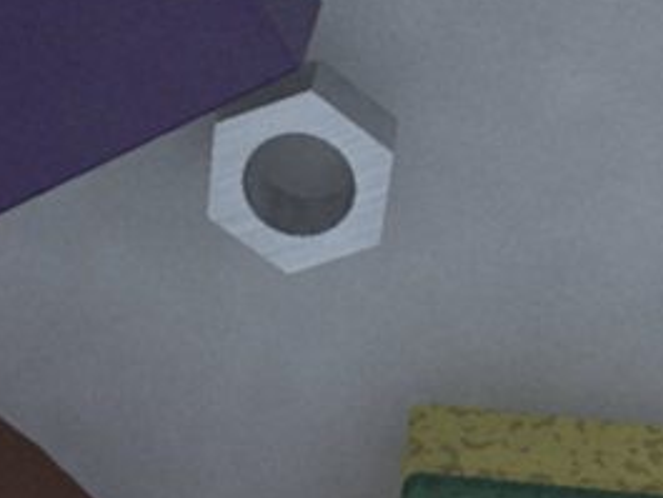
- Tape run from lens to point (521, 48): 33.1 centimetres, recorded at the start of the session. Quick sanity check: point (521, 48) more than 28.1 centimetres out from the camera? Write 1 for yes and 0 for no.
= 1
